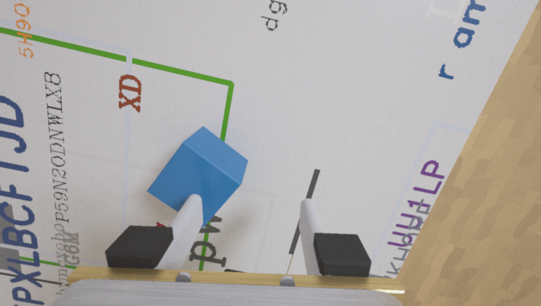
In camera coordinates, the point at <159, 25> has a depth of 155 mm.
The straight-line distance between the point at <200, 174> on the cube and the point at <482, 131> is 1290 mm.
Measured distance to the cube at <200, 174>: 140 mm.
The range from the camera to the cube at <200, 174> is 140 mm.
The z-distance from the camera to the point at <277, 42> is 154 mm.
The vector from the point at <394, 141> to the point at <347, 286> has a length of 127 mm.
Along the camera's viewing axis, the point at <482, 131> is 998 mm out.
